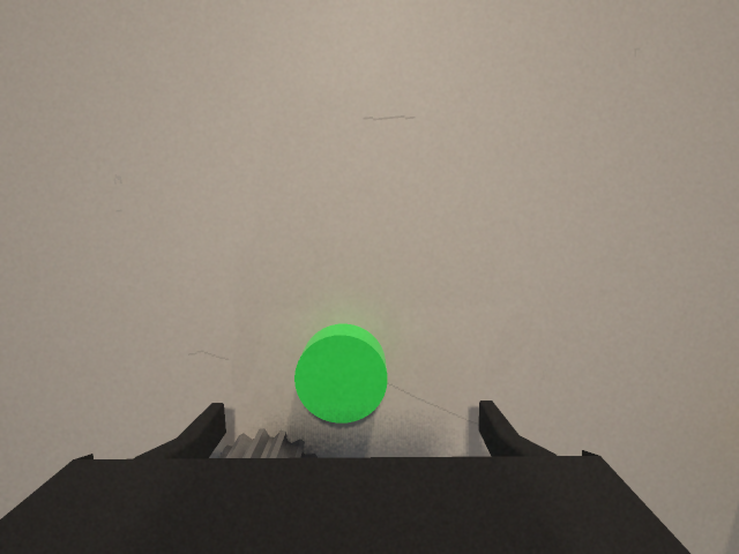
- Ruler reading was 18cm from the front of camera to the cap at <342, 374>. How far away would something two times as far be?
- 36cm
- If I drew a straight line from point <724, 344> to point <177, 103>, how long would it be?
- 28.7cm
